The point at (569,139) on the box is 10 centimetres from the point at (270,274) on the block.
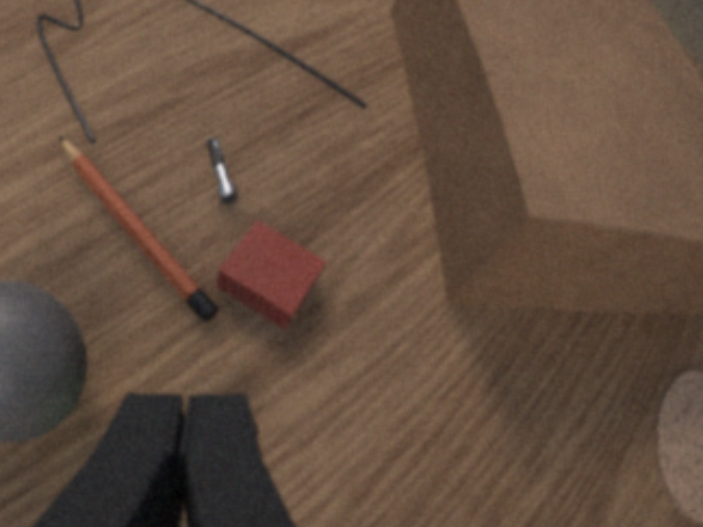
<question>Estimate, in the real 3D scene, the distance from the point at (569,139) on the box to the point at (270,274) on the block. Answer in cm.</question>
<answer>10</answer>
